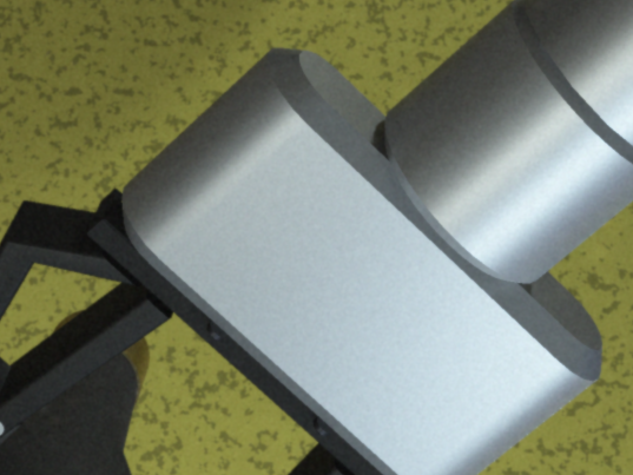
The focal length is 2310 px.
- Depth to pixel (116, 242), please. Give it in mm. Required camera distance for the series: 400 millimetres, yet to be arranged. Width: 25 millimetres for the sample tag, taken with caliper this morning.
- About 521 millimetres
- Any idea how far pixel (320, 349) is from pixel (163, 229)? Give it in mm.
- About 45 millimetres
